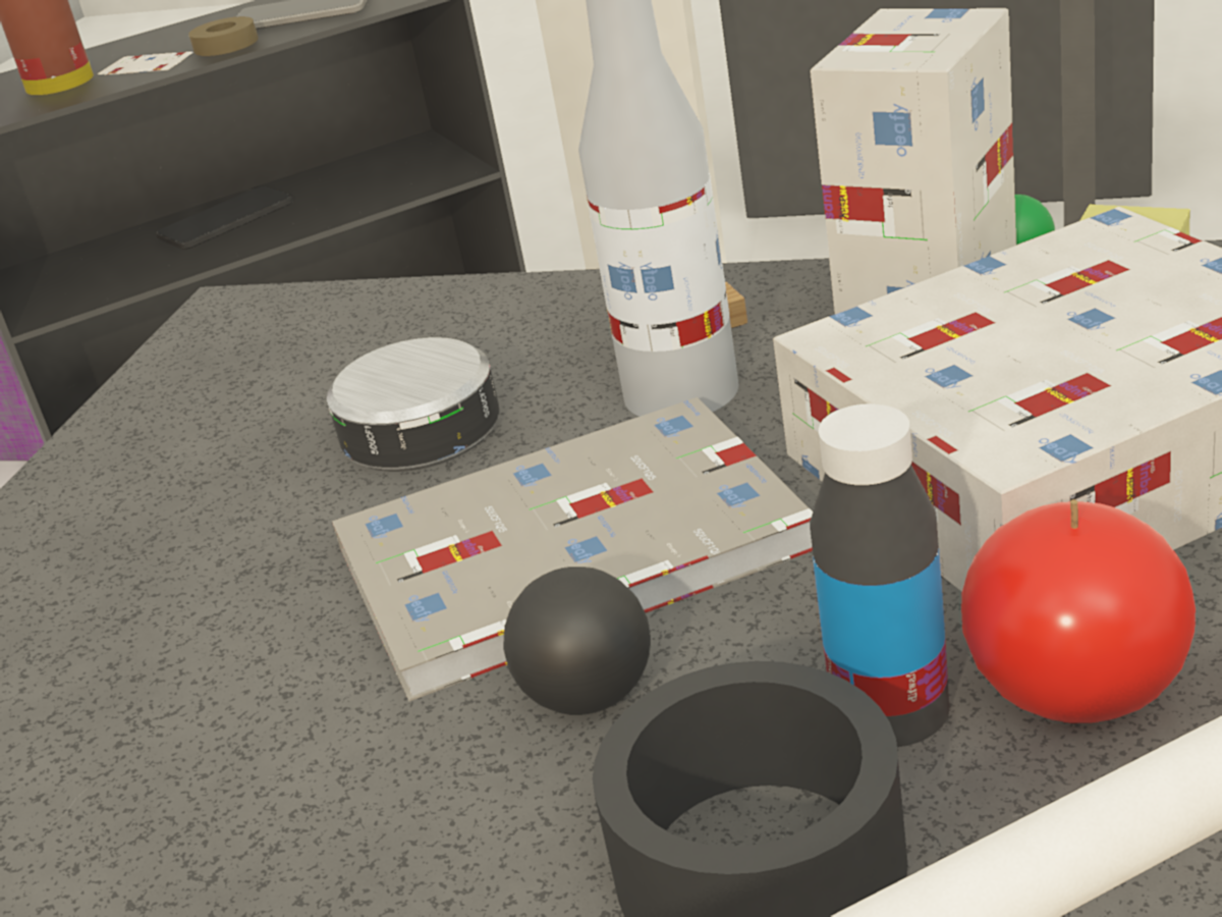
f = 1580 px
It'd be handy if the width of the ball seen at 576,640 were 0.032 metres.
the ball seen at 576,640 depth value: 0.579 metres
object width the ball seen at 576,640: 0.055 metres
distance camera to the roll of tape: 0.555 metres
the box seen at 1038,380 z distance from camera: 0.646 metres
